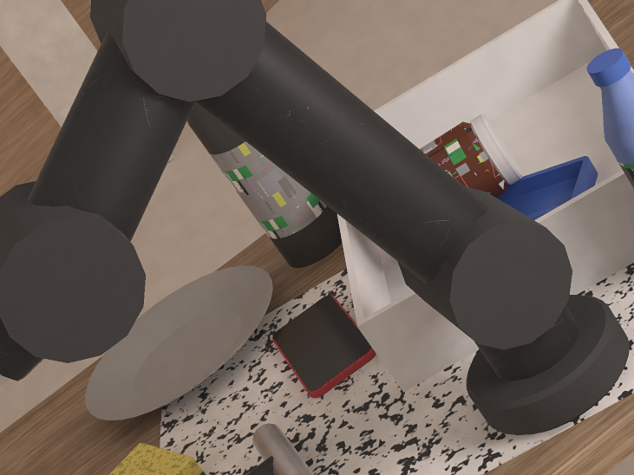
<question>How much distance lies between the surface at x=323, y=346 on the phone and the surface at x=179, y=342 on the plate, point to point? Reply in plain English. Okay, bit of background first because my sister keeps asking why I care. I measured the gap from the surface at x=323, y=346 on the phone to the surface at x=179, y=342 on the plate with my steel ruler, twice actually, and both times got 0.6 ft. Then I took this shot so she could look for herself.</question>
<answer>Measured point to point, the surface at x=323, y=346 on the phone and the surface at x=179, y=342 on the plate are 0.6 ft apart.</answer>
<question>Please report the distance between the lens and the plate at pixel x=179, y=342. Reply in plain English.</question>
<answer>The camera depth at the plate at pixel x=179, y=342 is 4.4 ft.</answer>
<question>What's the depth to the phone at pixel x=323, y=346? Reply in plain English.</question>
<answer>The depth of the phone at pixel x=323, y=346 is 4 ft.</answer>
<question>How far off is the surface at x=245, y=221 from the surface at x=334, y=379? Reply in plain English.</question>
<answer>A string stretched from the surface at x=334, y=379 to the surface at x=245, y=221 would measure 6.6 ft.</answer>
